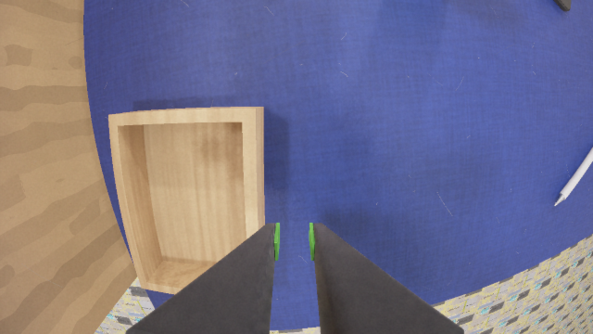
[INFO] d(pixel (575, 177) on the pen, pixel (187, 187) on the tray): 38 cm
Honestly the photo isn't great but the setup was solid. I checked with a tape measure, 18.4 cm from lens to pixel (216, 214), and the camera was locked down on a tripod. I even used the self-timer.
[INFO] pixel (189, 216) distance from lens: 18.5 cm
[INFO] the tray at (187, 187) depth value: 17.9 cm
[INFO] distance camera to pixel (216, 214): 18.4 cm
